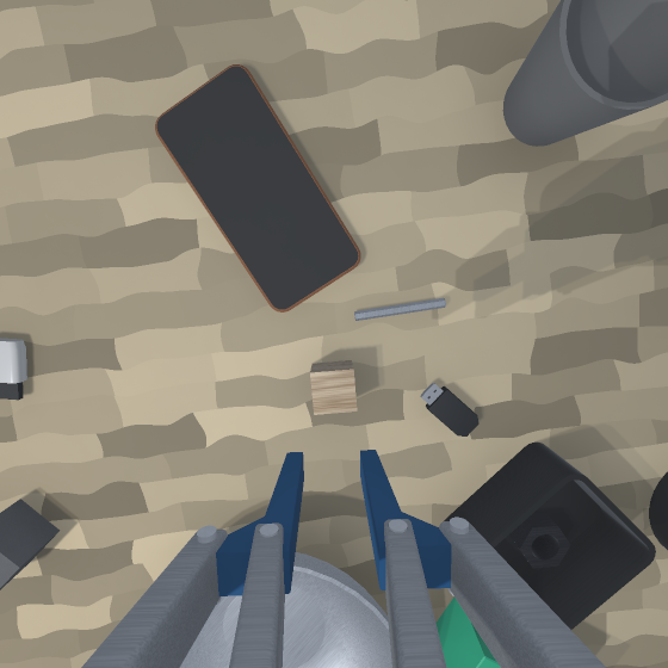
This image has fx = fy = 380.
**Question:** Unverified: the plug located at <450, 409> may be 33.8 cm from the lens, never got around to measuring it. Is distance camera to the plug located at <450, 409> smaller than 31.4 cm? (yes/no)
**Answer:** yes

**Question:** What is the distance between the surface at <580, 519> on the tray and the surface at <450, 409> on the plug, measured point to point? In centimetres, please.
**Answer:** 13.9 cm

